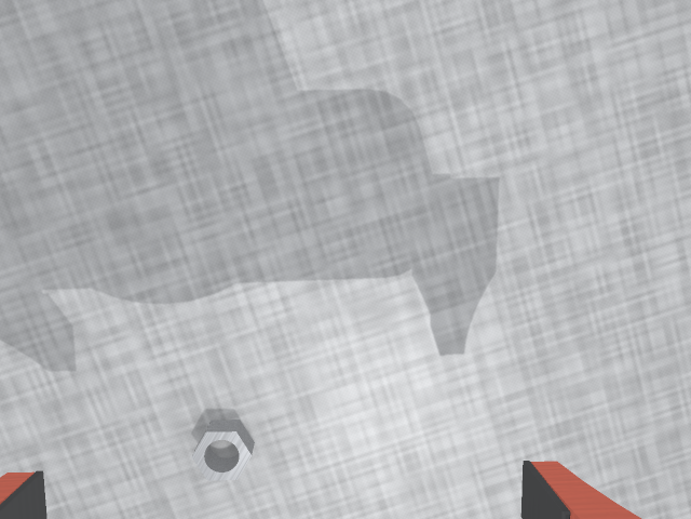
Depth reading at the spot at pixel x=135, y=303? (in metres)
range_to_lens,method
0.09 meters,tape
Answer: It's 0.09 m, as stated.
